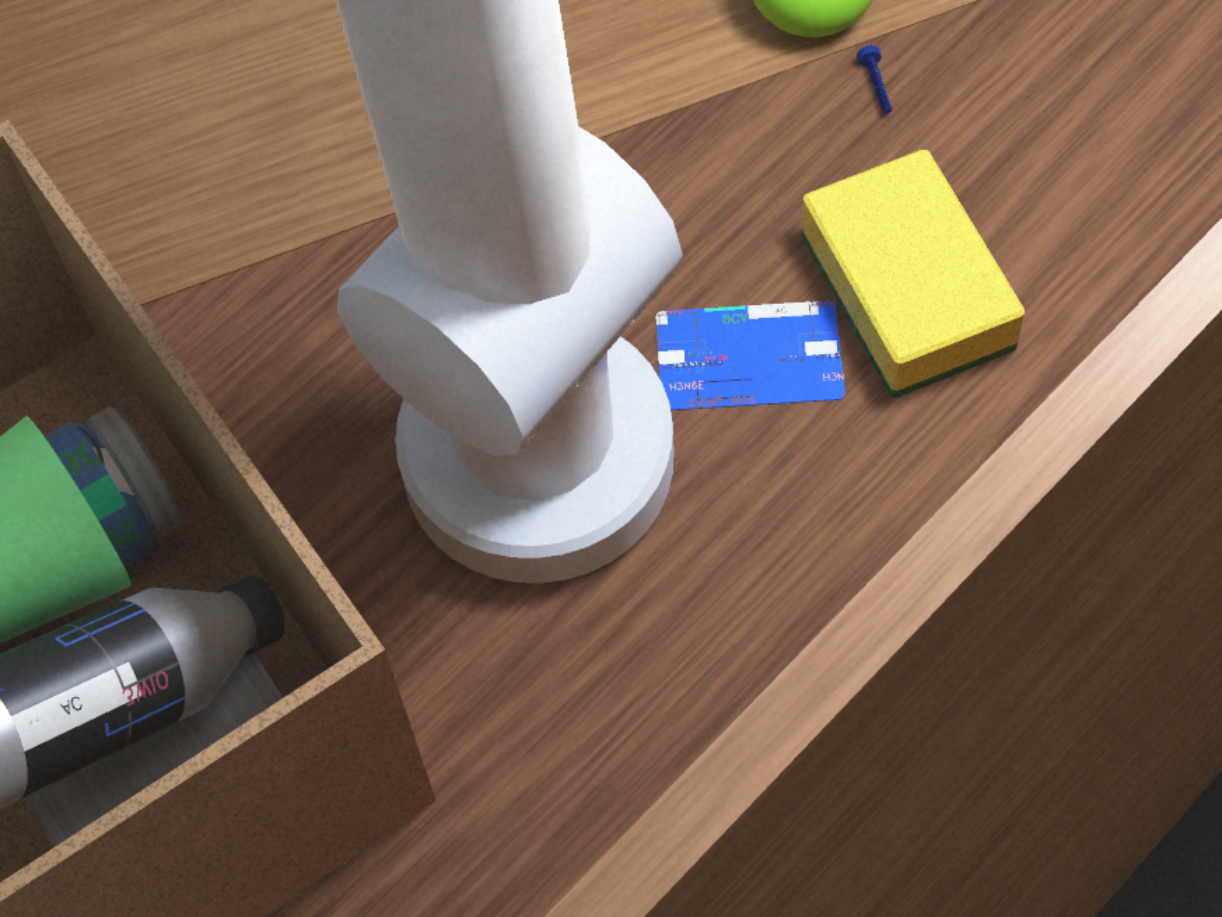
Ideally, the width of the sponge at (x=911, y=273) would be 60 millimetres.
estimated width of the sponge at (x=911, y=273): 72 millimetres.
